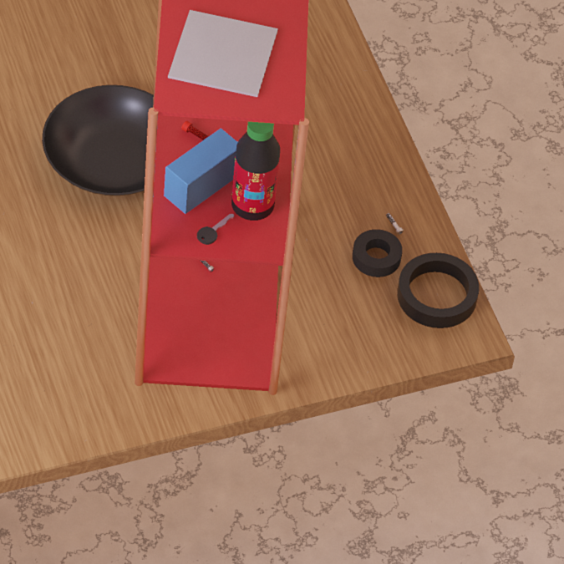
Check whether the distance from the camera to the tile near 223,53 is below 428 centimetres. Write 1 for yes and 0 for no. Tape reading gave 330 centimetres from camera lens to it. 1
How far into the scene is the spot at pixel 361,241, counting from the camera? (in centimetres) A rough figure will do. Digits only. 379
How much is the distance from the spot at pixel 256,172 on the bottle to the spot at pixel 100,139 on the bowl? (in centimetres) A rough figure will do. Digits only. 51
